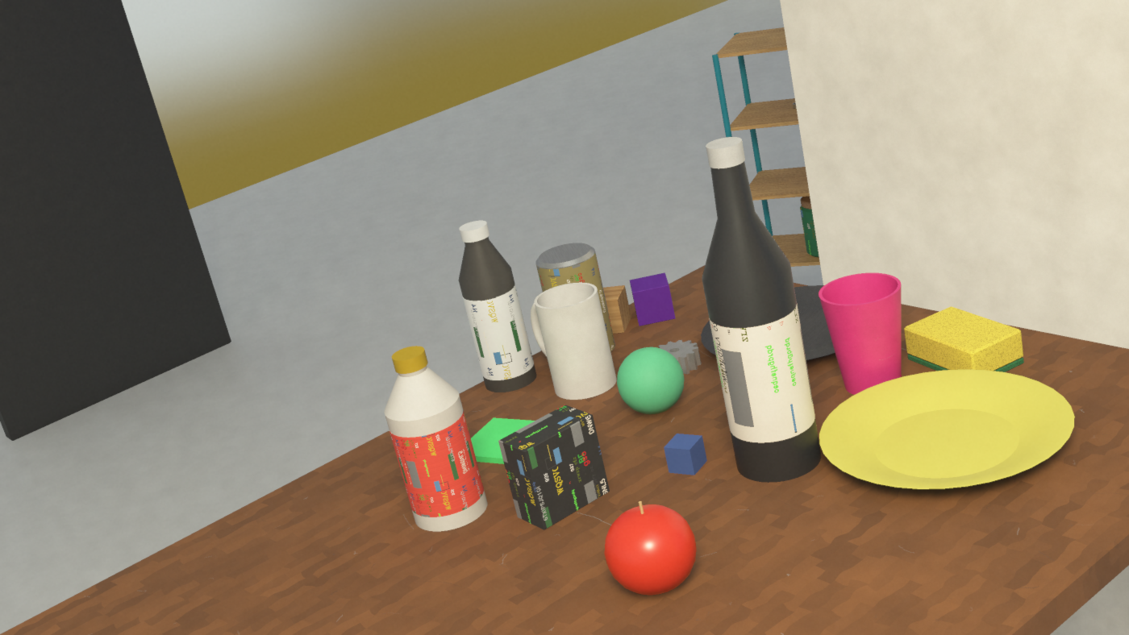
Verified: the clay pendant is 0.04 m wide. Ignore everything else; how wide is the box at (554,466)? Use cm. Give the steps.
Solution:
Distance from the camera ≈ 128.1 cm
Endpoints: (508, 479), (601, 455)
Size in the image = √((601 − 508)² + (479 − 455)²) = 96 px
Focal length ≈ 1440 px
Real size = distance from the camera × size in the image / focal length = 128.1 × 96 / 1440 = 8.5 cm
